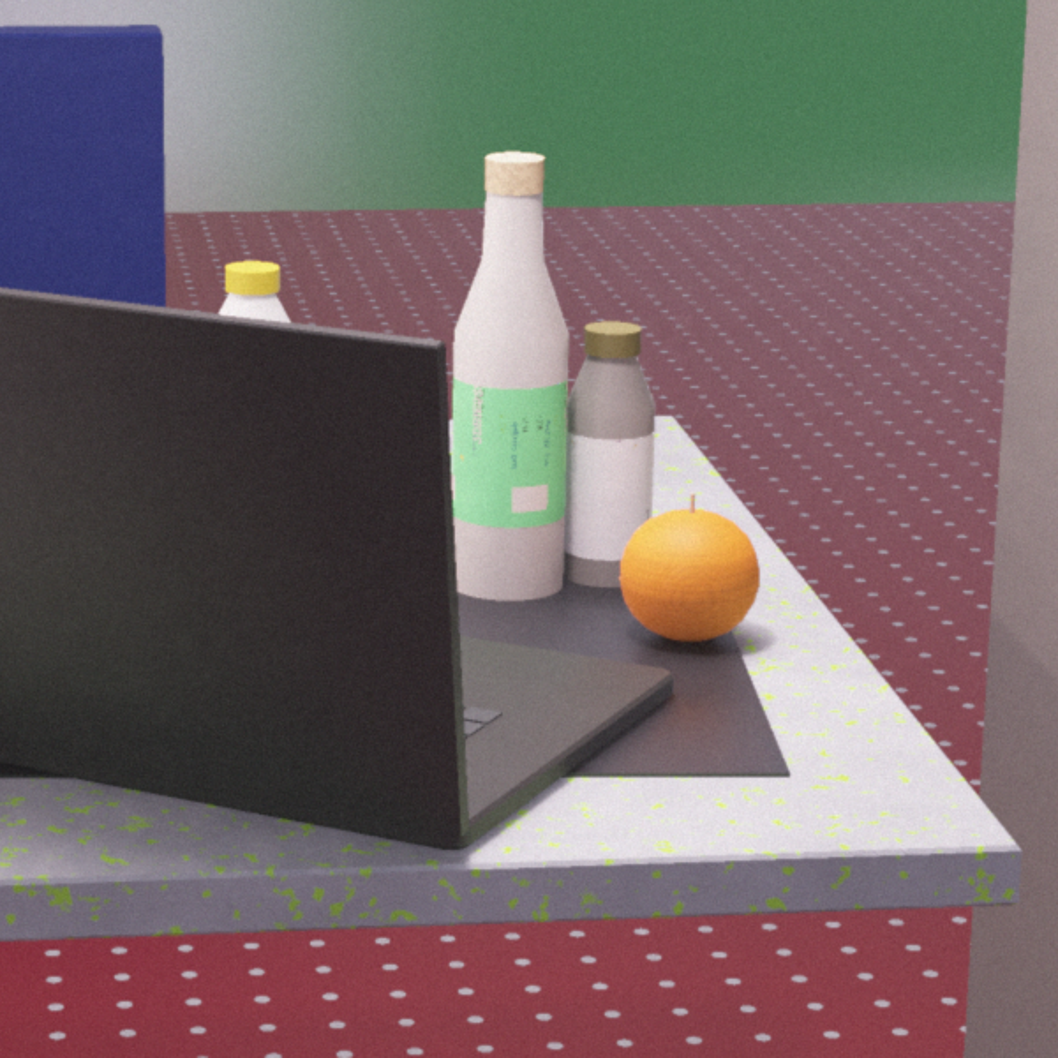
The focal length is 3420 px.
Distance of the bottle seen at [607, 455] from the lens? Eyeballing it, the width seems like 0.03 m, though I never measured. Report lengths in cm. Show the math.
Physical size ≈ 4.6 cm
Endpoints: (567, 453), (654, 456)
Apparent size = √((654 − 567)² + (456 − 453)²) = 87 px
Distance from the camera = focal length × physical size / apparent size = 3420 × 4.6 / 87 = 180.8 cm
